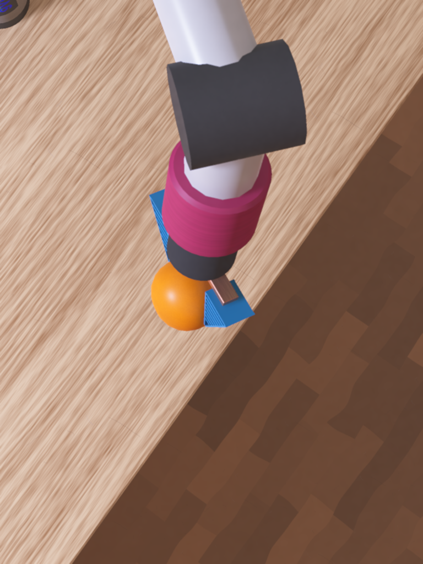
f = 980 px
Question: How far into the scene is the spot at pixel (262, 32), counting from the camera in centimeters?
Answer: 103.2 cm

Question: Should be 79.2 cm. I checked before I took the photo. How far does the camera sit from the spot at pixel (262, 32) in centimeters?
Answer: 79.2 cm

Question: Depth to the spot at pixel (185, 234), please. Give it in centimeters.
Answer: 53.7 cm

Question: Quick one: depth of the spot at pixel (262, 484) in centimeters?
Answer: 142.3 cm

